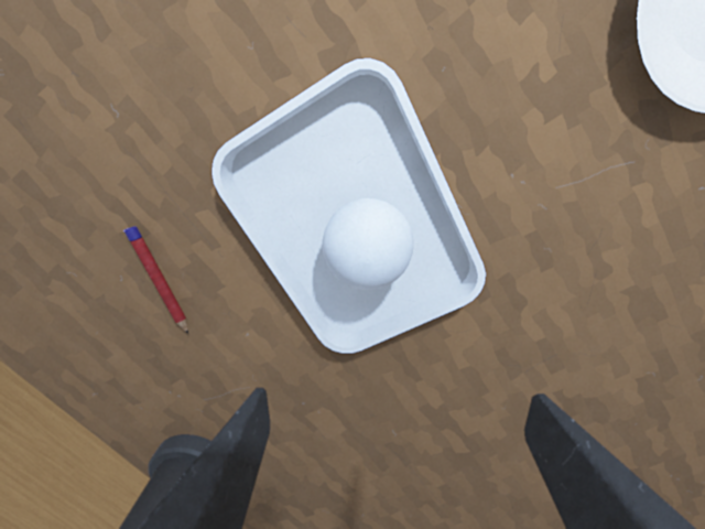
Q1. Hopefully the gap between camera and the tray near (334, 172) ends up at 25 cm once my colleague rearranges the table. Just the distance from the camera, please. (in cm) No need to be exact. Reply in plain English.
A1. Around 26 cm.

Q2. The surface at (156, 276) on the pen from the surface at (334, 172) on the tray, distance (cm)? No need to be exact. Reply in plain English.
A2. Somewhere around 18 cm.

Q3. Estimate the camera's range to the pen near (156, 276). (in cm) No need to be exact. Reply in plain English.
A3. The pen near (156, 276) sits about 29 cm away.

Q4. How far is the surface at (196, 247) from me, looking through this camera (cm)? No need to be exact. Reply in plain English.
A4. Roughly 29 cm.

